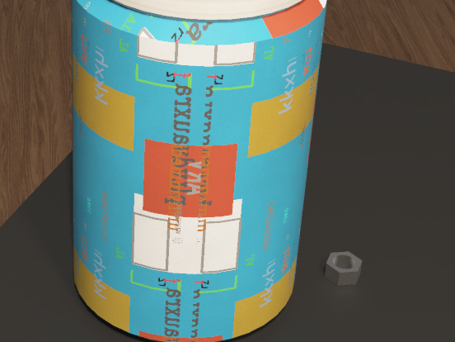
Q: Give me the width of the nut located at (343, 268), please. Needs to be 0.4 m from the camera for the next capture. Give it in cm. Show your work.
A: Depth ≈ 48.6 cm
Endpoints: (326, 268), (360, 268)
Size in the image = 360 − 326 = 34 px
Focal length ≈ 1240 px
True size = depth × size in the image ÷ focal length = 48.6 × 34 ÷ 1240 = 1.3 cm
